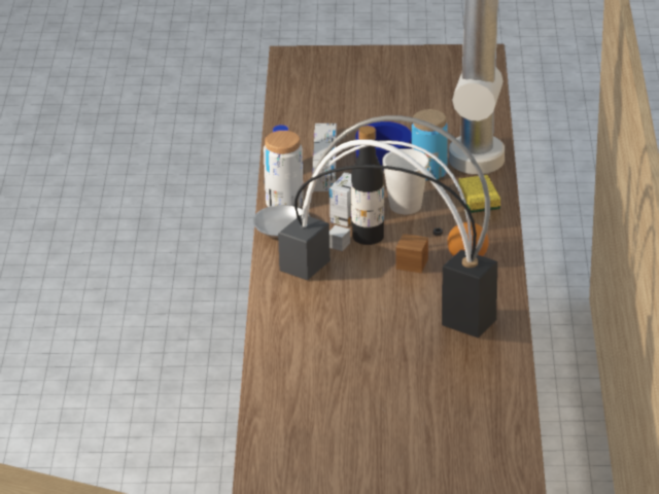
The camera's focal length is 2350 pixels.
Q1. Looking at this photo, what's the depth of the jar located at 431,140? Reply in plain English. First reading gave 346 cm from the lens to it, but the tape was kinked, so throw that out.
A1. In camera coordinates, the jar located at 431,140 has a depth of 450 cm.

